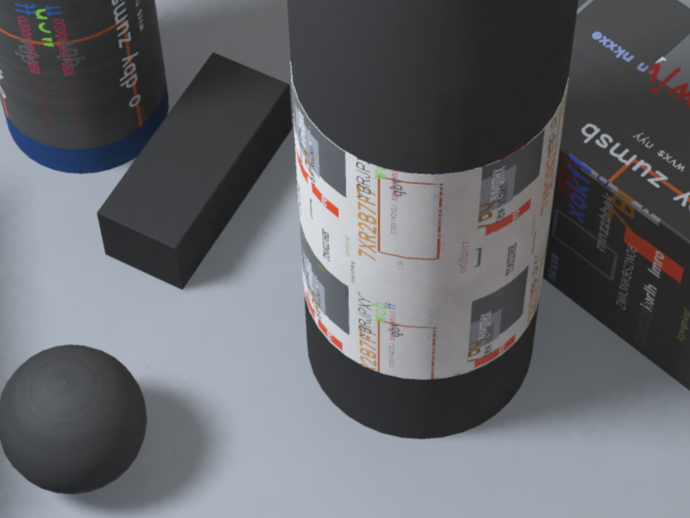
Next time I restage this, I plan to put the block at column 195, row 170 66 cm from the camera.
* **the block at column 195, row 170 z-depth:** 67.9 cm
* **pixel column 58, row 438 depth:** 60.8 cm
